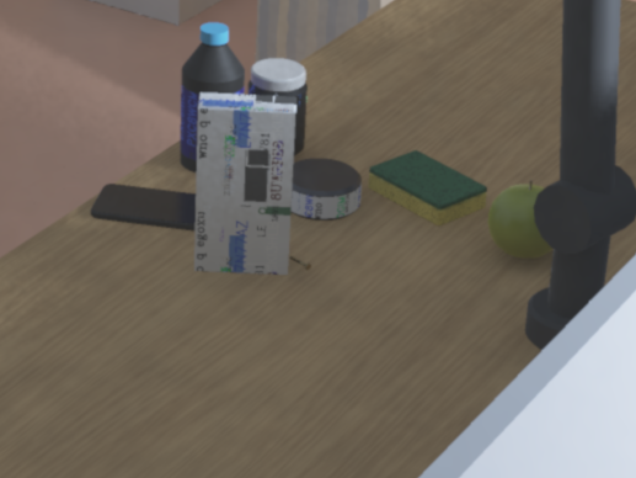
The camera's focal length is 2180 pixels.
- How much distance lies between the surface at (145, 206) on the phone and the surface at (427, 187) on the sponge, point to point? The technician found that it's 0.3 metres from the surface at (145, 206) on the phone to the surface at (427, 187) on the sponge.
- 0.3 metres.
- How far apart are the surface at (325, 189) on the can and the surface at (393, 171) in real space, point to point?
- About 0.1 metres.
